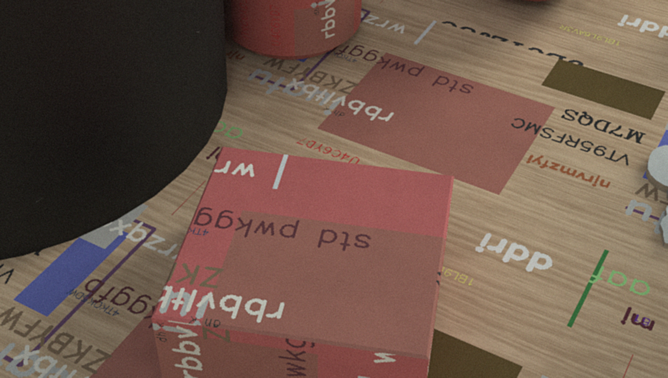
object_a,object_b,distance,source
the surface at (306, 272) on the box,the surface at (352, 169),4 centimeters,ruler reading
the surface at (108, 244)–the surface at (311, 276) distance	7 centimeters
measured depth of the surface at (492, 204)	30 centimeters
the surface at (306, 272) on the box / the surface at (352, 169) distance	4 centimeters
